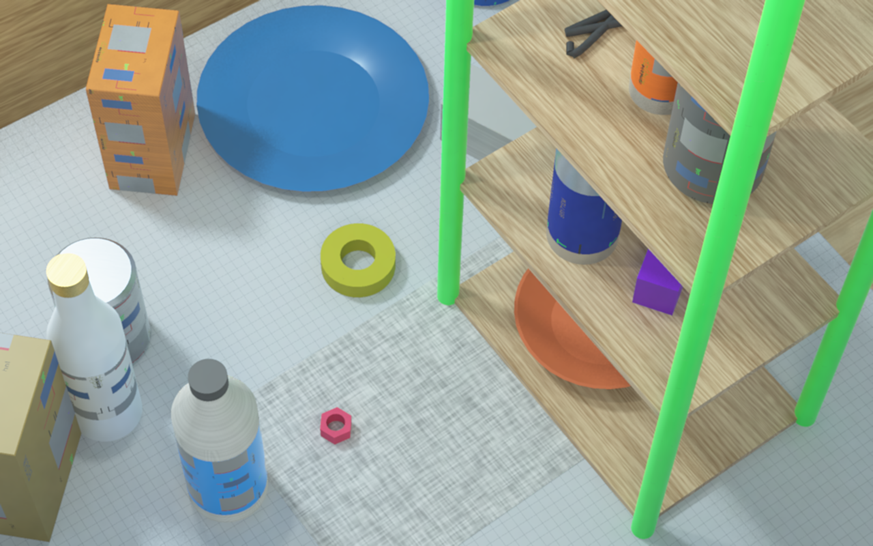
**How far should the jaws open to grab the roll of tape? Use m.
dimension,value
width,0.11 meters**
0.11 meters

